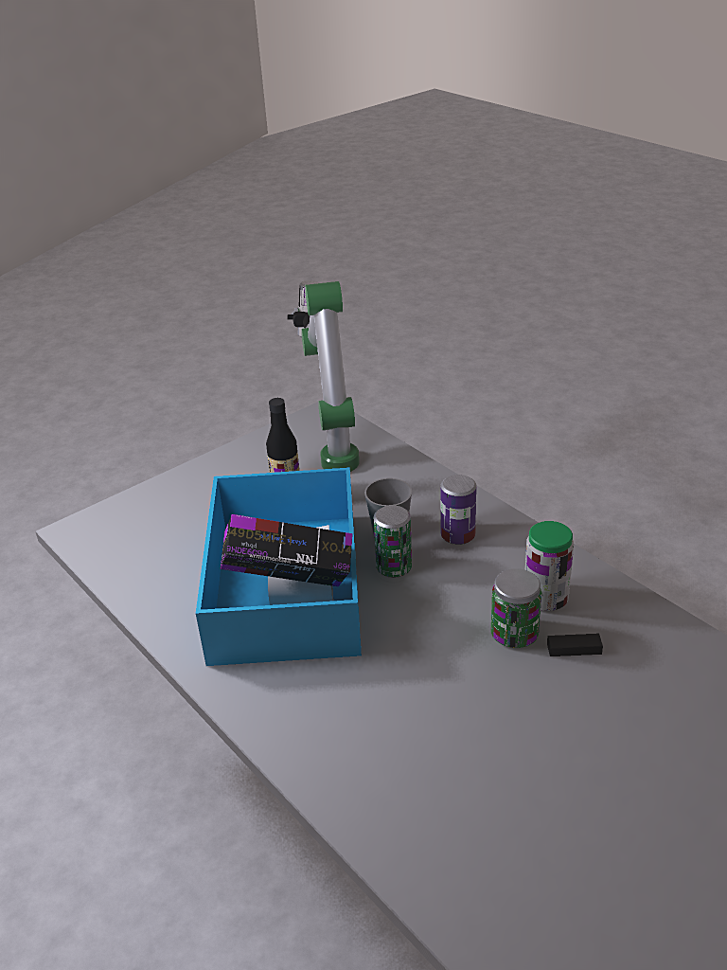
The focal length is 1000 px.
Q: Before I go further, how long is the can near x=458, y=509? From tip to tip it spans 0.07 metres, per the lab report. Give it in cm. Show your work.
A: Actual size = 7.0 cm (given)
Answer: 7.0 cm
